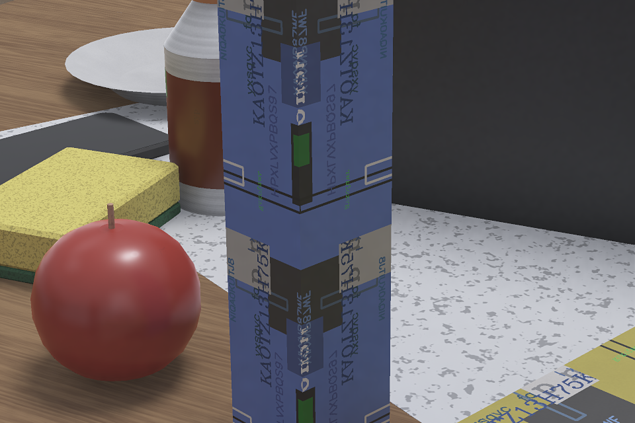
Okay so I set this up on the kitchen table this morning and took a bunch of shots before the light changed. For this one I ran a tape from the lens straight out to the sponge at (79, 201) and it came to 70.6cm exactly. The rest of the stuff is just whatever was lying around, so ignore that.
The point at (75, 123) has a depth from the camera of 87.5cm.
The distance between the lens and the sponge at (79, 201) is 70.6cm.
